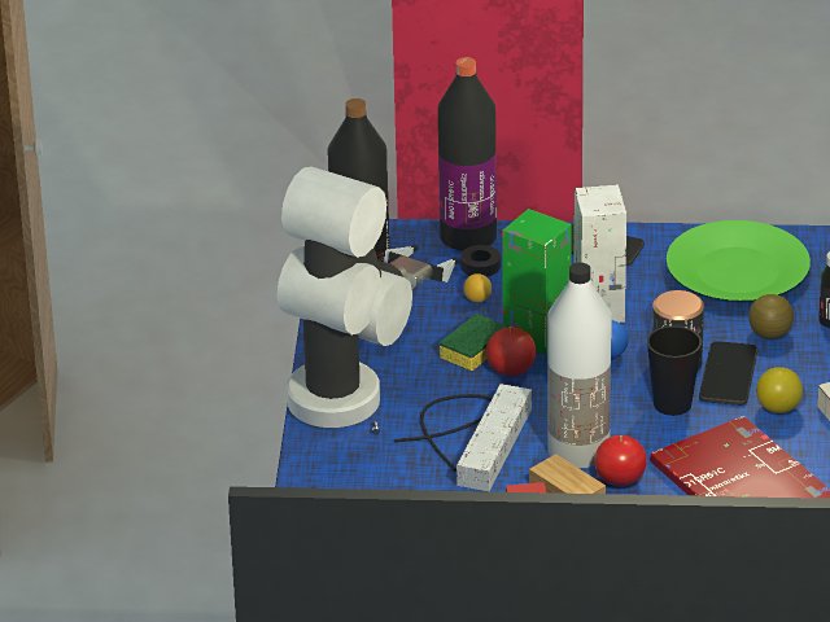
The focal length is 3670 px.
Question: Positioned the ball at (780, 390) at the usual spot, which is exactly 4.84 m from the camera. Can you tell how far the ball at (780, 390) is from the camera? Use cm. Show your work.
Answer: Distance ~ 484.0 cm (from the question)
There's nothing to calculate: the depth is 484.0 cm.
